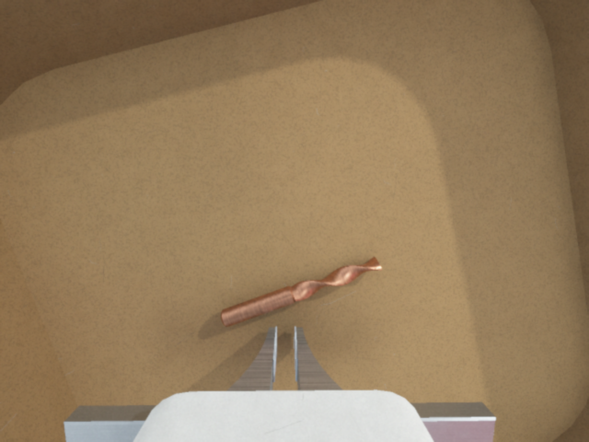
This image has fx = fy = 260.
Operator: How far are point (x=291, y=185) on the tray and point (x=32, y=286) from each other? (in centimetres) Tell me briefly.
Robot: Straight line: 12.8 cm.
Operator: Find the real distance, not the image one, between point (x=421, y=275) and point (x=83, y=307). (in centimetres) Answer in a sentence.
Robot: That's roughly 16.4 cm.
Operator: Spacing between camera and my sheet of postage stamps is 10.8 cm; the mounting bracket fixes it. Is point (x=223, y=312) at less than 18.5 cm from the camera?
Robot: Yes.
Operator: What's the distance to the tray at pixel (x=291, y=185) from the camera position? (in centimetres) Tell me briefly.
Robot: 12.4 cm, roughly.
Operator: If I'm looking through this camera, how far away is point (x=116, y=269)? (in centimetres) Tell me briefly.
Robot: About 12.3 cm.
